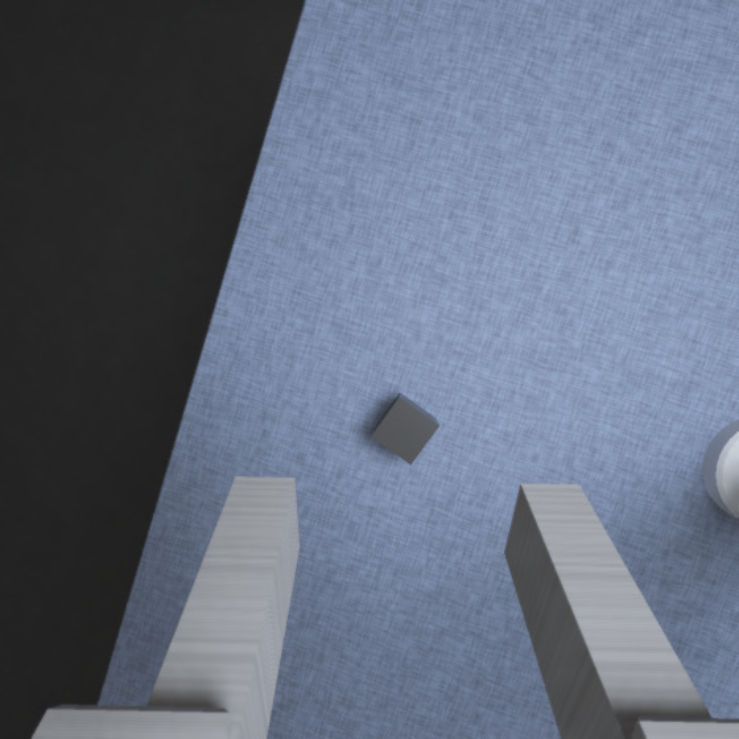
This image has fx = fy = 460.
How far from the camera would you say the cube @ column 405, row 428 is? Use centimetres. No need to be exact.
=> approximately 37 cm
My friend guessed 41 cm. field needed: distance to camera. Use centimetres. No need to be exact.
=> approximately 37 cm
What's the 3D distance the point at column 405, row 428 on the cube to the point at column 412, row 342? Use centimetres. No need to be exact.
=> approximately 8 cm
